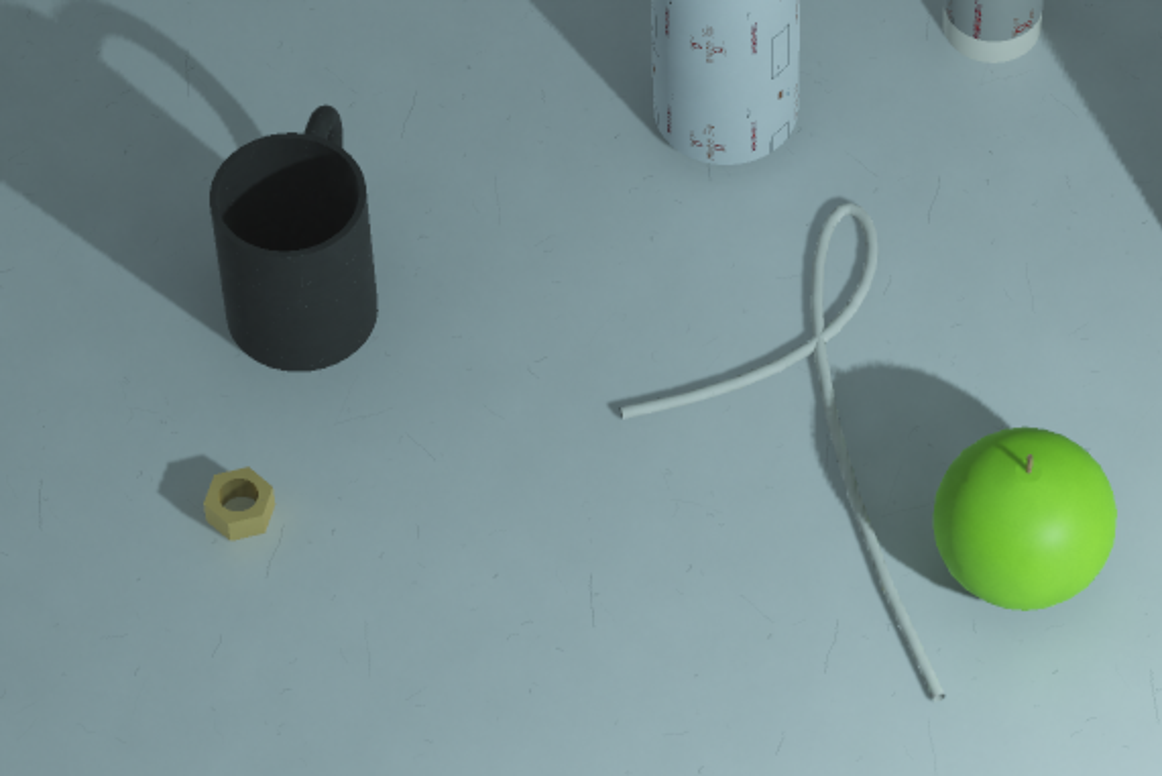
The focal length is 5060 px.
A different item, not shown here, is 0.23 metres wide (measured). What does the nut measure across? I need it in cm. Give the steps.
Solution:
Depth ≈ 211.2 cm
Endpoints: (206, 512), (273, 495)
Apparent size = √((273 − 206)² + (512 − 495)²) = 69 px
Real size = depth × apparent size / focal length = 211.2 × 69 / 5060 = 2.9 cm
